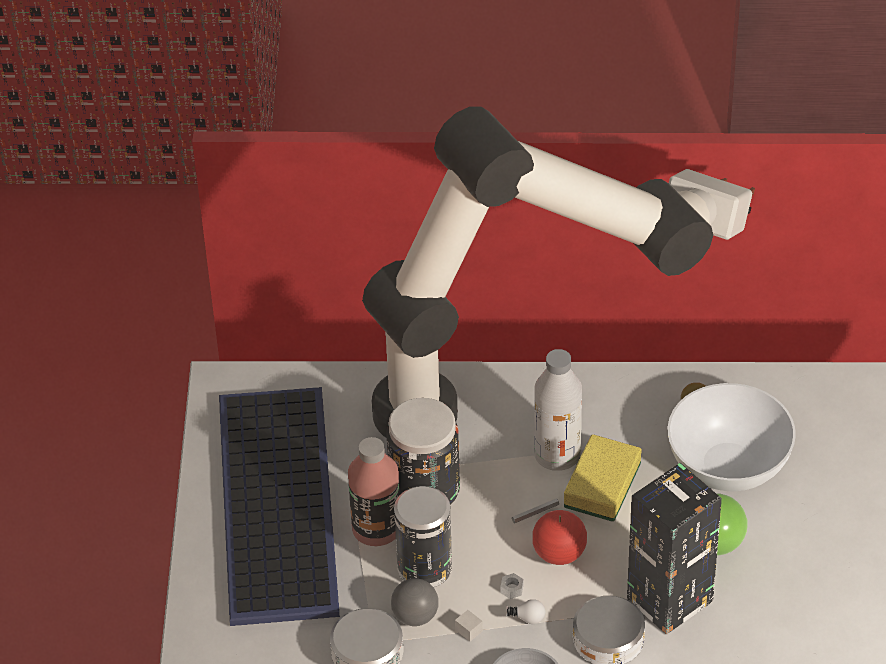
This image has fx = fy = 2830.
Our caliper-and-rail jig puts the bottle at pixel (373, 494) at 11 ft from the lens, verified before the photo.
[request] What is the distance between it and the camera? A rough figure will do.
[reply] Depth: 11 ft.
